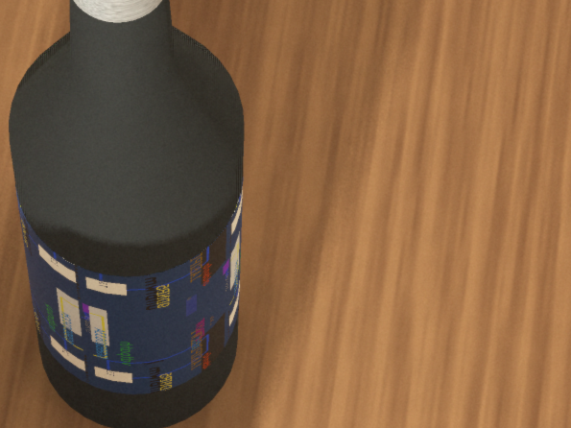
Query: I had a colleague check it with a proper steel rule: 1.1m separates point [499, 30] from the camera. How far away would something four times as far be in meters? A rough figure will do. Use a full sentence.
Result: That comes to 4.4m.
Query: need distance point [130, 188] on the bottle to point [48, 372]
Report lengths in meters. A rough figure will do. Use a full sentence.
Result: Measured point to point, point [130, 188] on the bottle and point [48, 372] are 0.19m apart.
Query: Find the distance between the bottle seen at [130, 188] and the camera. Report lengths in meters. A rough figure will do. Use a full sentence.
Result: The depth of the bottle seen at [130, 188] is 0.85m.
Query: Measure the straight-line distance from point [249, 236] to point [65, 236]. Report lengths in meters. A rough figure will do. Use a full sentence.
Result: As the crow flies, point [249, 236] to point [65, 236] is 0.19m.
